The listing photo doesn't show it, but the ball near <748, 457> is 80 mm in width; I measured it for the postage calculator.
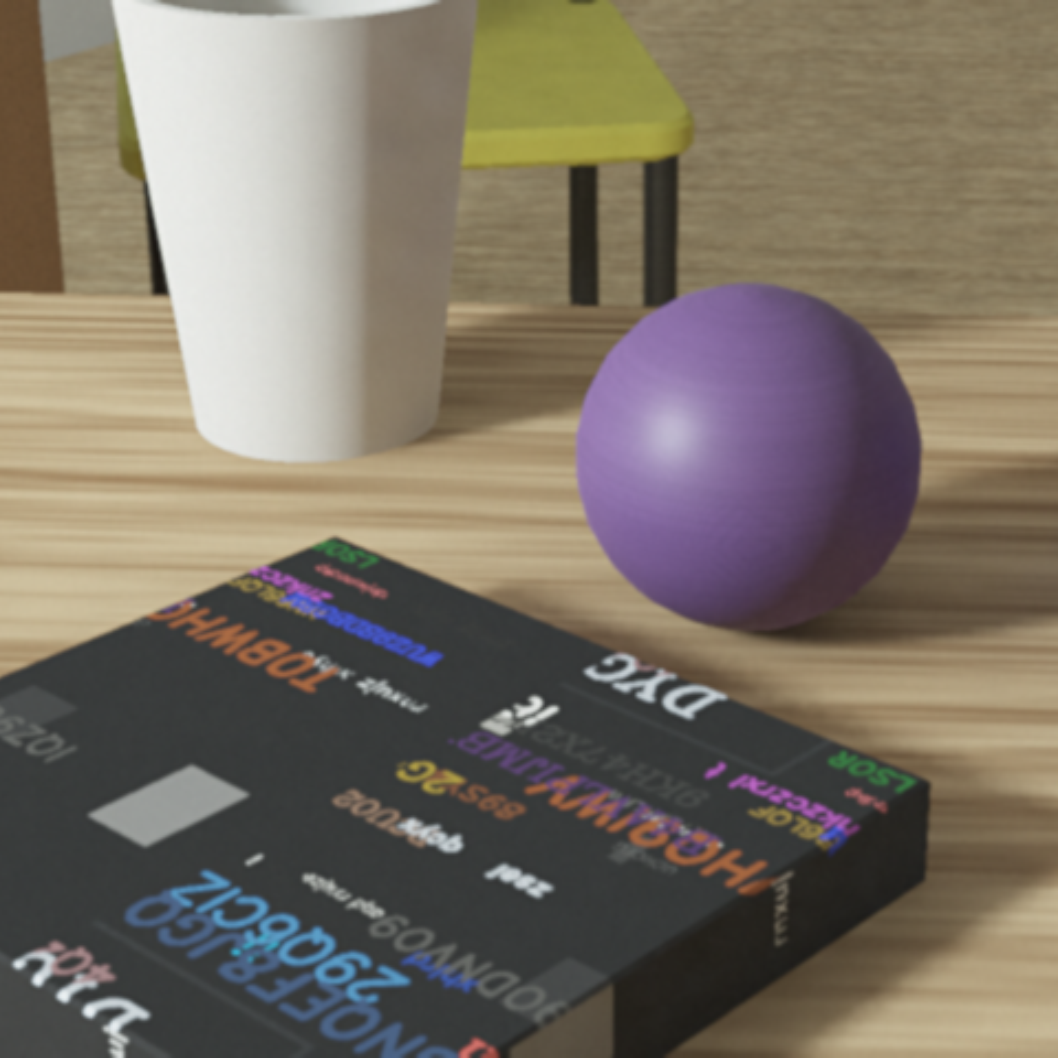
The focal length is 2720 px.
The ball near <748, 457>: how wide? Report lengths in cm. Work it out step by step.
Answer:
Actual size ≈ 8.0 cm (your figure)
So the width is 8.0 cm.
